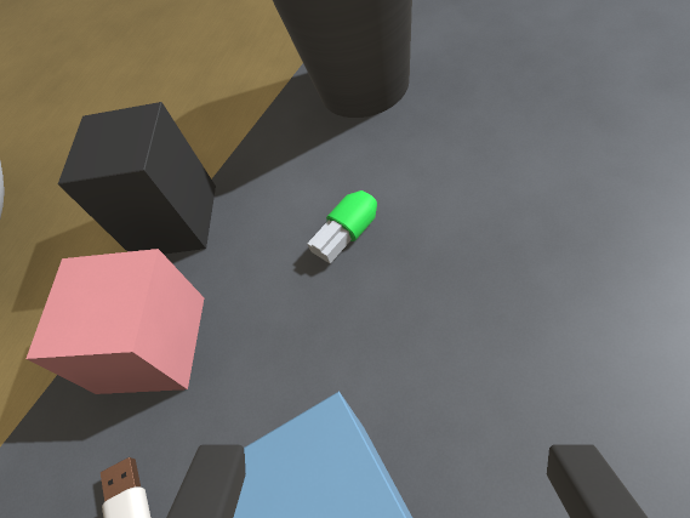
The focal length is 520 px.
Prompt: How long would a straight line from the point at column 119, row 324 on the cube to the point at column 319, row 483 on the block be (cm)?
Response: It comes to 9.3 centimeters.

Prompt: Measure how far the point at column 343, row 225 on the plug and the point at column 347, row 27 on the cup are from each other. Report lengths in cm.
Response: 8.5 centimeters

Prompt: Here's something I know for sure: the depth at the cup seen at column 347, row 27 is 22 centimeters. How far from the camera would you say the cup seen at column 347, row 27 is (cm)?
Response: According to the information above, 22 centimeters.

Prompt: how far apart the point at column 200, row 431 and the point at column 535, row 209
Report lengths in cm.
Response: It comes to 16.4 centimeters.

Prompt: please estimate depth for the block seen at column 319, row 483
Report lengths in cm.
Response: 14.1 centimeters from the camera.

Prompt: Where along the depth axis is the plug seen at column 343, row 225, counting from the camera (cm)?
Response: It's 22.3 centimeters away.

